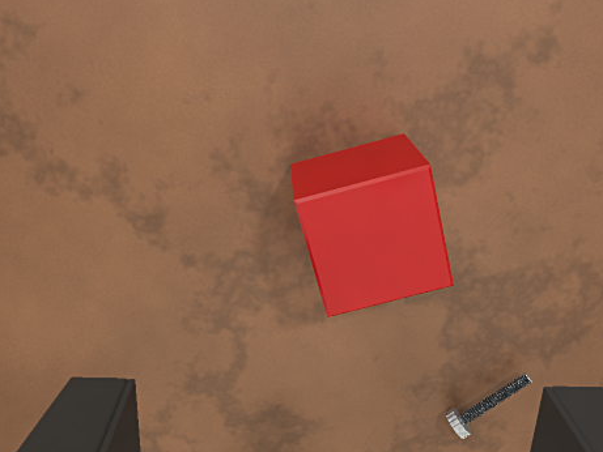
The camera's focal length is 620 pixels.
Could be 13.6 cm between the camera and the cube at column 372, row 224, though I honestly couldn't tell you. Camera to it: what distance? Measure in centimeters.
18.1
